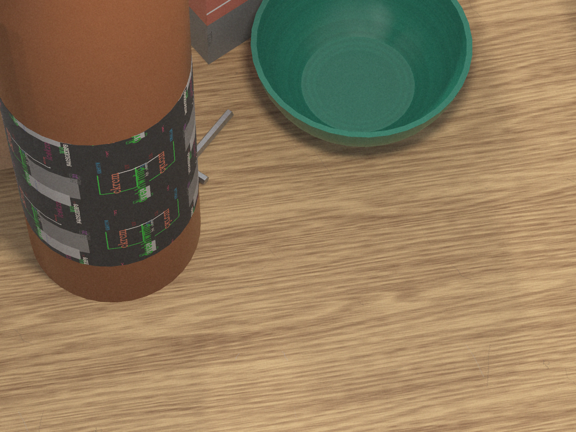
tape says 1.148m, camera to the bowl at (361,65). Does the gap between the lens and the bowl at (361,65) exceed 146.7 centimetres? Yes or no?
no
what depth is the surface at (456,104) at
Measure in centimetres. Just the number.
114.1
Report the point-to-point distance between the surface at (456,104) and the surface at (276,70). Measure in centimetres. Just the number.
11.1
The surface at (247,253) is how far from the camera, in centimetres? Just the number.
109
